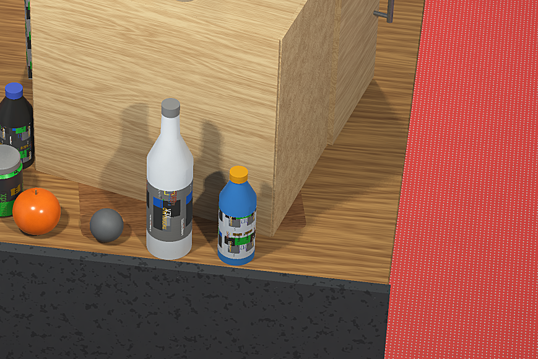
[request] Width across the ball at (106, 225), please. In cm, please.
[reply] 6 cm.
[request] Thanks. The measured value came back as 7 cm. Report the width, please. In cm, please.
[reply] 7 cm.
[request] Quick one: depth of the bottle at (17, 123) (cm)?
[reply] 536 cm.
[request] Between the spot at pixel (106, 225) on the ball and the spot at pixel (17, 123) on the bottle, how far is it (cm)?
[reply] 32 cm.
